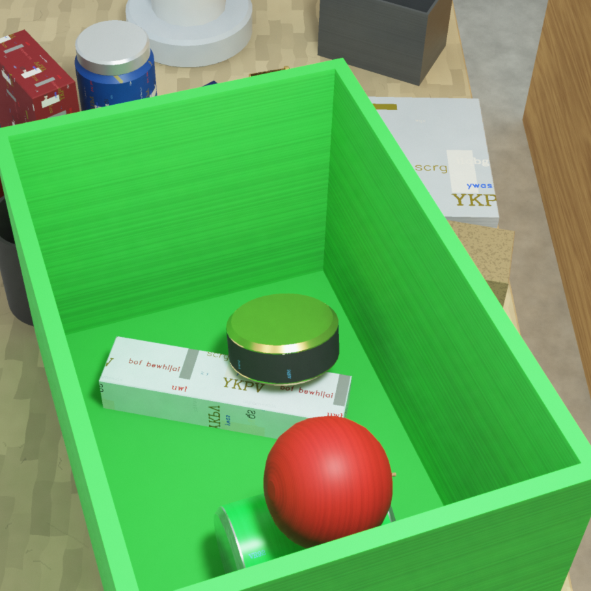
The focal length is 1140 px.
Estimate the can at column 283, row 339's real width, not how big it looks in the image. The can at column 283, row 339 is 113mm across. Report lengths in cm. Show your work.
True size ≈ 11.3 cm (from the question)
There's nothing to calculate: the width is 11.3 cm.
